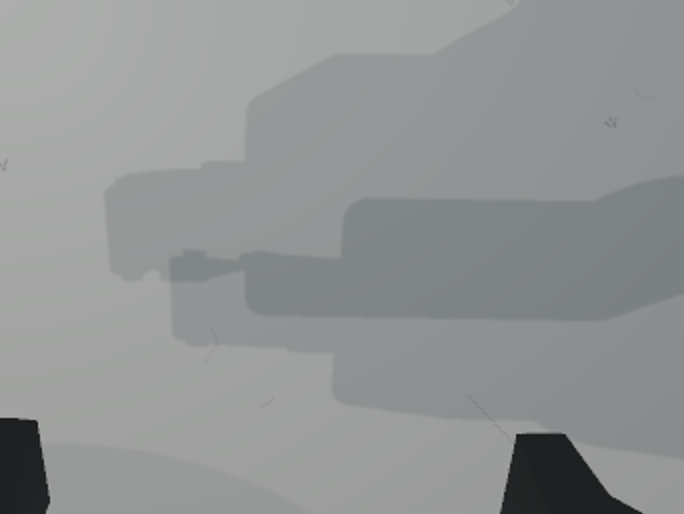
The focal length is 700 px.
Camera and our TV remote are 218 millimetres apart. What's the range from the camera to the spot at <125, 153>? around 146 millimetres
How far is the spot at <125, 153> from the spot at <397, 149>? around 59 millimetres
